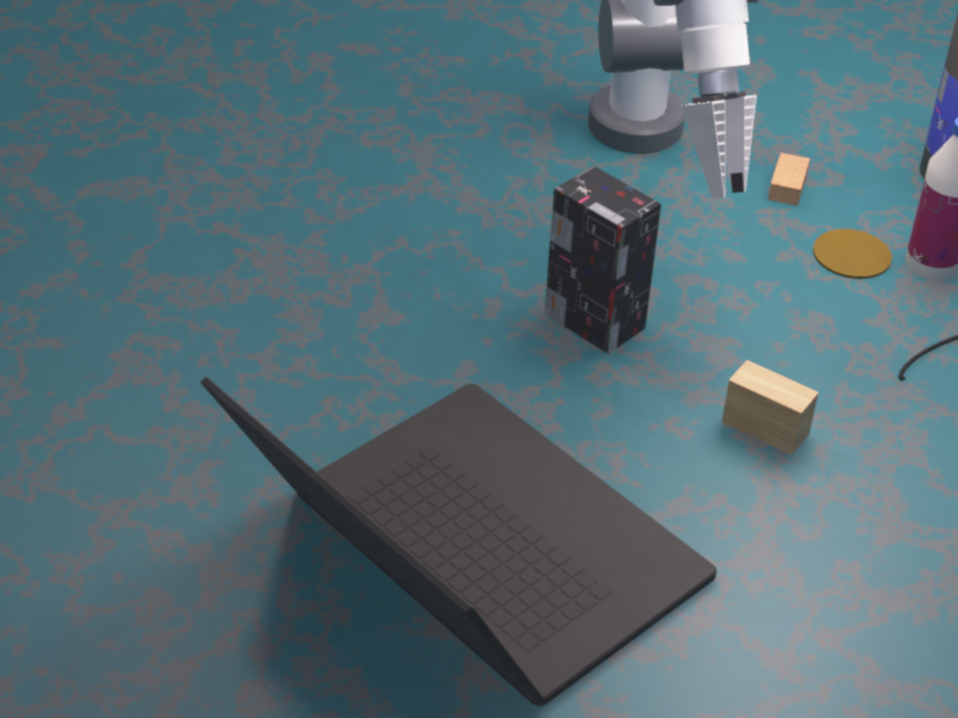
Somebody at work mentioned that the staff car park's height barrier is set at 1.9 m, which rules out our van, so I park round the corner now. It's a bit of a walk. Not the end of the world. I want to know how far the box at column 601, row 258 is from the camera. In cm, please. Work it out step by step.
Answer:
True span: about 19.1 cm
Edge pixels: (589, 341), (610, 174)
Apparent span = sqrt((610 - 589)^2 + (341 - 174)^2) = 168 px
Focal length: about 1710 px
Distance = focal length * true span / apparent span = 1710 * 19.1 / 168 = 194.4 cm
